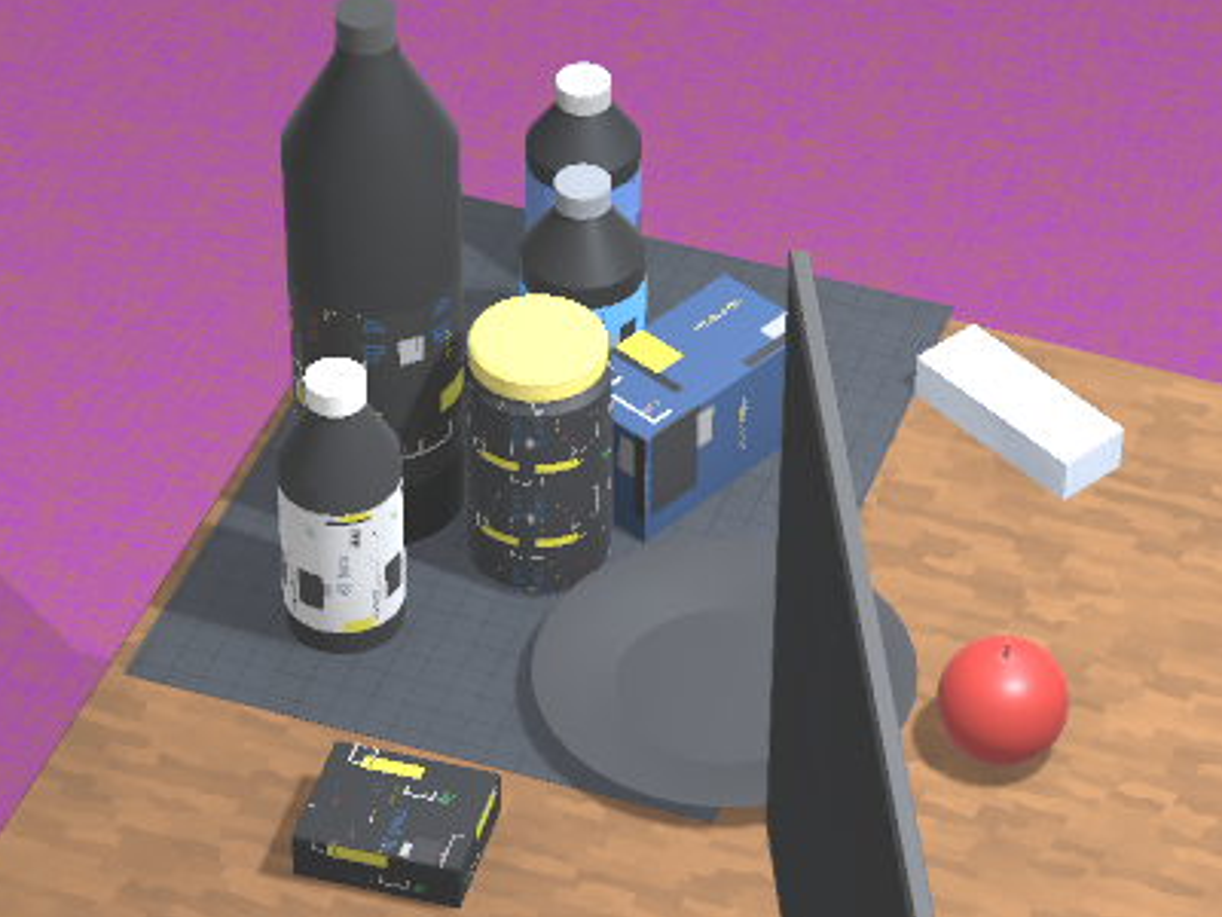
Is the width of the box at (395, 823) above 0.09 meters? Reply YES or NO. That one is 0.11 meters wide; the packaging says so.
YES
